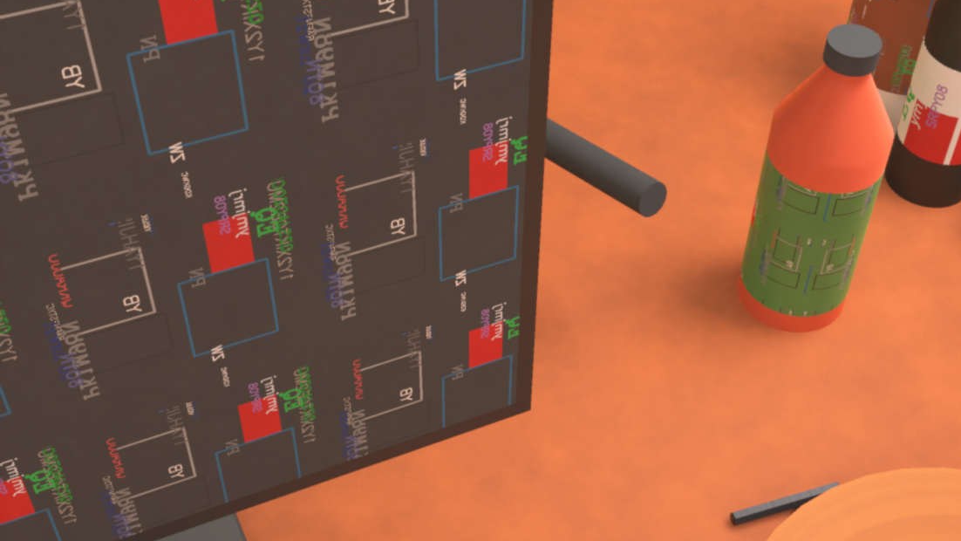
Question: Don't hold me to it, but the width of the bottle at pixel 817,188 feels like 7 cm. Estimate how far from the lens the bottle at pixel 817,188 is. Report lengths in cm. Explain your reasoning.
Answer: True span ≈ 6.8 cm
Edge pixels: (763, 163), (877, 192)
Span in pixels = √((877 - 763)² + (192 - 163)²) = 118 px
Focal length ≈ 1390 px
Distance from the camera = focal length × true span / span in pixels = 1390 × 6.8 / 118 = 80.1 cm
